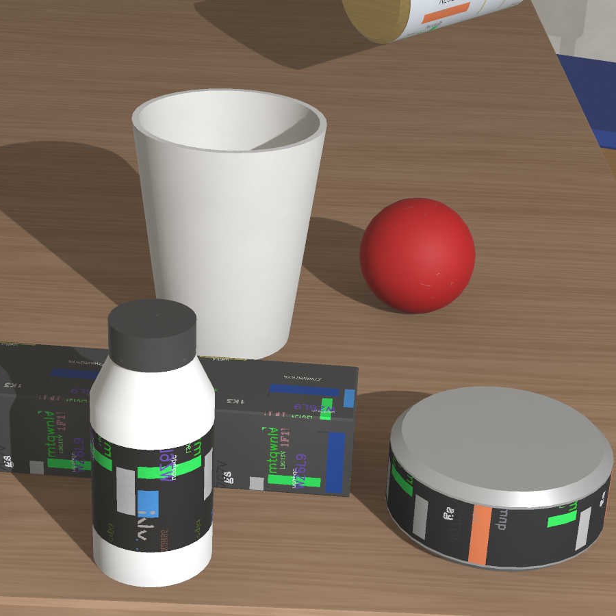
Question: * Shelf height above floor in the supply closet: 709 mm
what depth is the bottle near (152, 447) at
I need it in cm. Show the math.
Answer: True size: about 10.3 cm
Edges: (152, 298), (152, 586)
Size in the image = 586 - 298 = 288 px
Focal length: about 1490 px
Depth = focal length * true size / size in the image = 1490 * 10.3 / 288 = 53.3 cm
